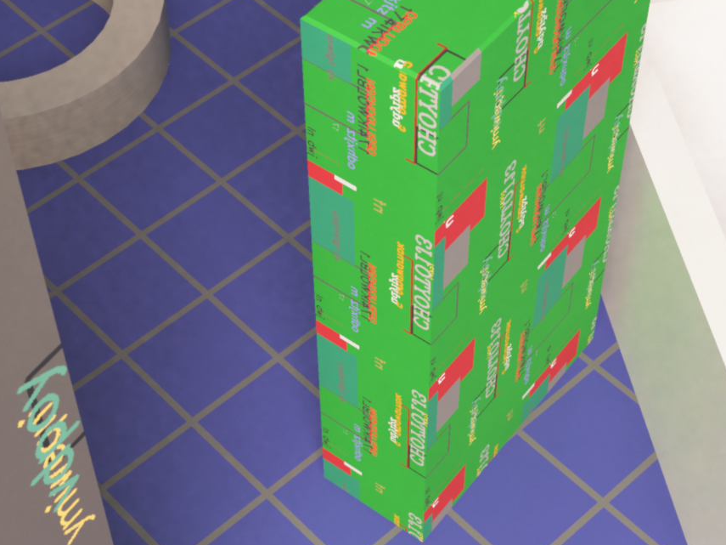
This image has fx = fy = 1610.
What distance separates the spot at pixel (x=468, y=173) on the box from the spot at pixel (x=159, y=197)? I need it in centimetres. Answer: 20.4 centimeters
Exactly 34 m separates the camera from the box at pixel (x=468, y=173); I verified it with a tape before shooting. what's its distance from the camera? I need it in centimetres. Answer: It looks closer to 33.9 centimeters, so I'd double-check that 34 m.
